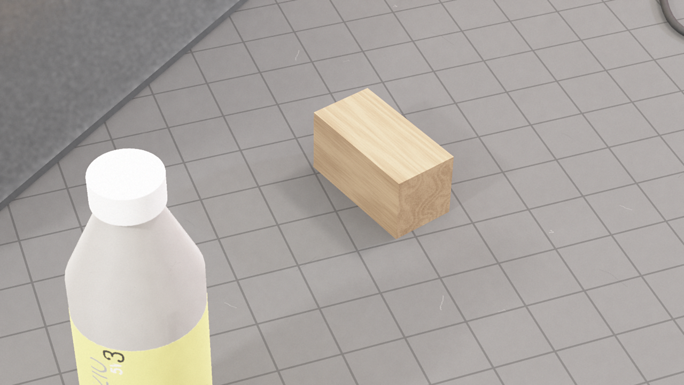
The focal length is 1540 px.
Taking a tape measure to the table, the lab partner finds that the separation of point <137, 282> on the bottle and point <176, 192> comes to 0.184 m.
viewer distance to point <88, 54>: 0.605 m
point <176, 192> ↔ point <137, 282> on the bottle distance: 0.184 m
